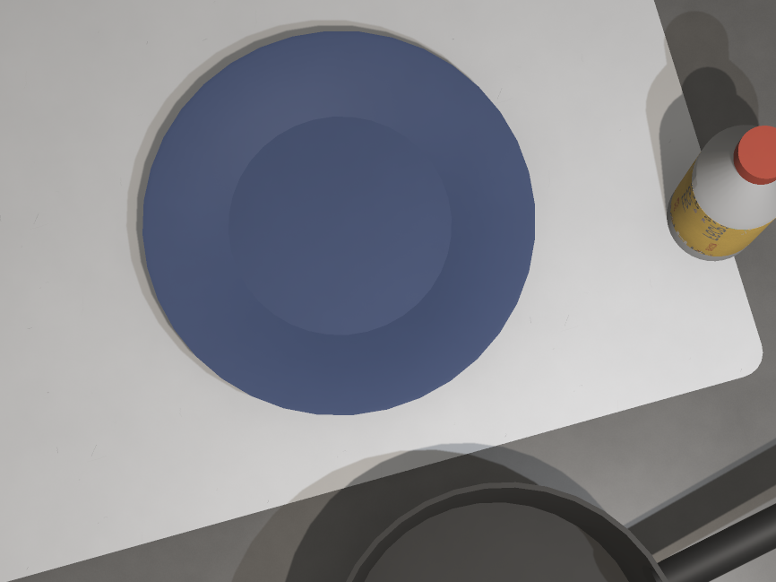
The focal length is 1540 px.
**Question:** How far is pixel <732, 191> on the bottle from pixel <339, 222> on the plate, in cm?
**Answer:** around 26 cm

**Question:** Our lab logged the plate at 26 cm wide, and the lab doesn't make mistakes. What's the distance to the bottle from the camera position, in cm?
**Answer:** around 91 cm

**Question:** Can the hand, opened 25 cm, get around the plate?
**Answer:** no

